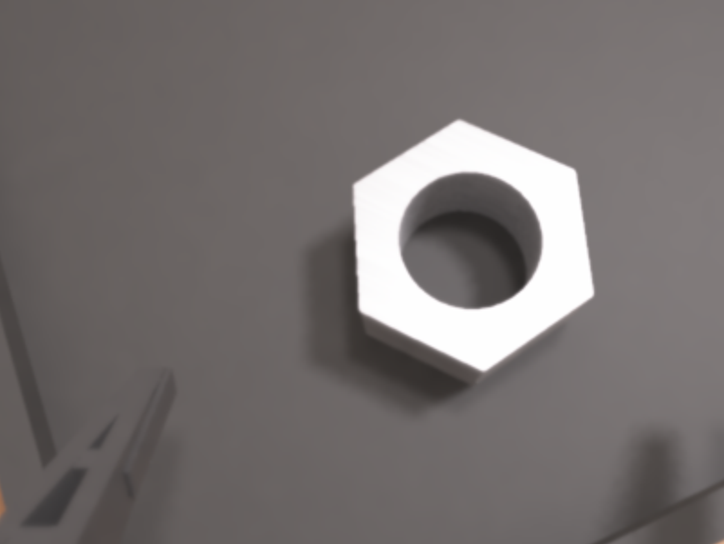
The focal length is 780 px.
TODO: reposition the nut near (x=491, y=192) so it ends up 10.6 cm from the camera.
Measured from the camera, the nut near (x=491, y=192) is 14.1 cm away.
